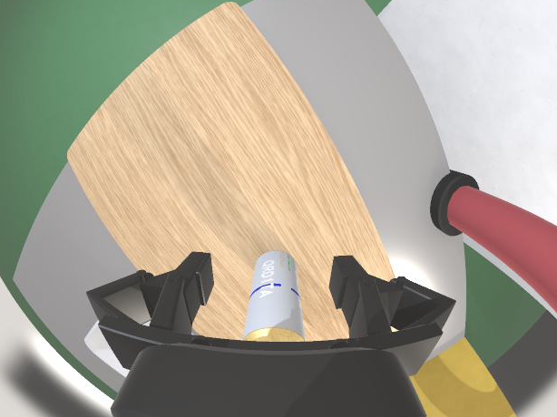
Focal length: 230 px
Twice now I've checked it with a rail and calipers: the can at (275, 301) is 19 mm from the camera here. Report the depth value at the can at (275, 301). That 19 mm doesn't fit this picture. I'd estimate 18.6 cm.
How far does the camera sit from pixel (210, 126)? 23.2 cm.
